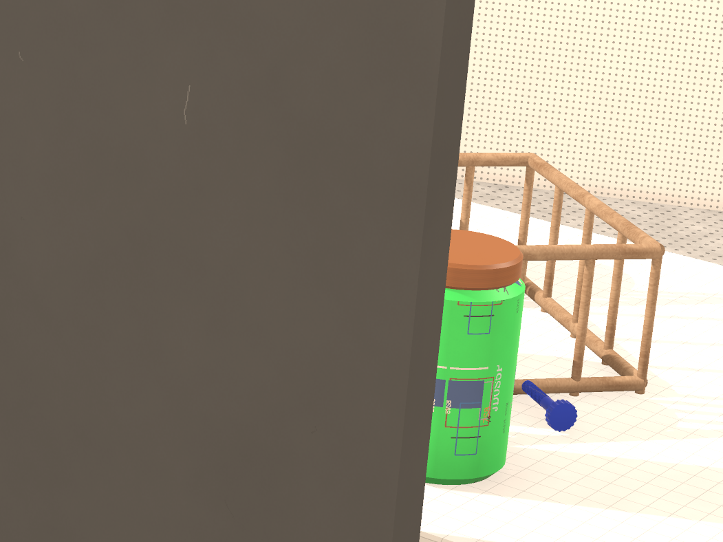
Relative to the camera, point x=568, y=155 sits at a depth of 5.1 meters.
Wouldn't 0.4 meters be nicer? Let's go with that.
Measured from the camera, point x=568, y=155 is 5.1 meters away.
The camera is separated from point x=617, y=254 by 1.5 meters.
